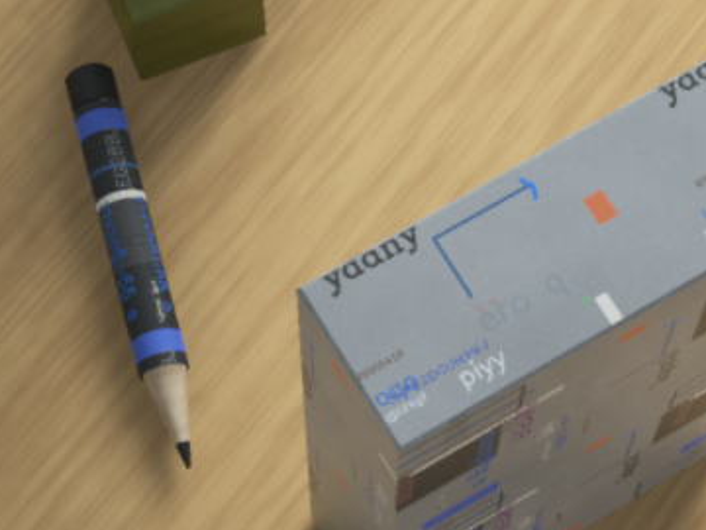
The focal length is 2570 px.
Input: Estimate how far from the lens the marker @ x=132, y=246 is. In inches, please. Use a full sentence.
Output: In camera coordinates, the marker @ x=132, y=246 has a depth of 25.3 inches.
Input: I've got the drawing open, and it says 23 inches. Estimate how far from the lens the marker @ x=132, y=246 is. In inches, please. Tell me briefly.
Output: The marker @ x=132, y=246 sits 23 inches from the camera.
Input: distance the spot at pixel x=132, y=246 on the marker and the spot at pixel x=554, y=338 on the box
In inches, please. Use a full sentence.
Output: Measured point to point, the spot at pixel x=132, y=246 on the marker and the spot at pixel x=554, y=338 on the box are 7 inches apart.
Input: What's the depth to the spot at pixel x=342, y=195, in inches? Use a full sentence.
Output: The spot at pixel x=342, y=195 has a depth from the camera of 23.7 inches.
